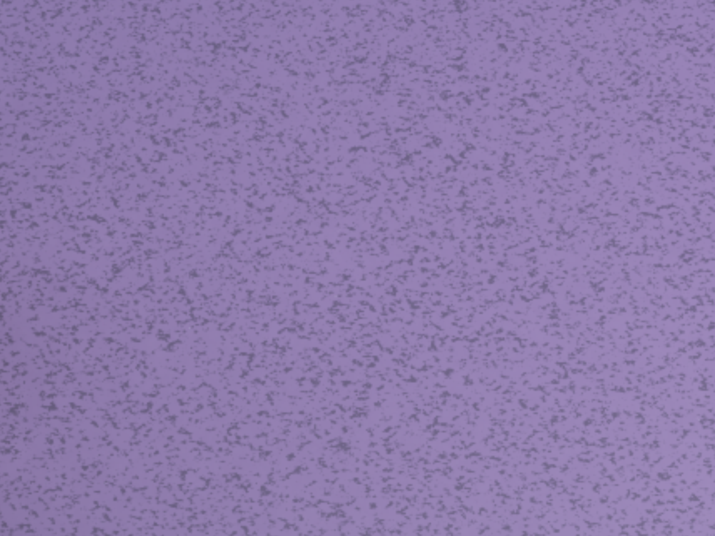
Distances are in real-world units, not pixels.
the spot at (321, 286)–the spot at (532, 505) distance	1 ft
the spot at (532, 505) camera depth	12.2 ft
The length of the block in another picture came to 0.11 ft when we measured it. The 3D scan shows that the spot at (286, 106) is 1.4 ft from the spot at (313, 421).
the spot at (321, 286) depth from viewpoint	13.2 ft
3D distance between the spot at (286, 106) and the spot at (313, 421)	1.4 ft
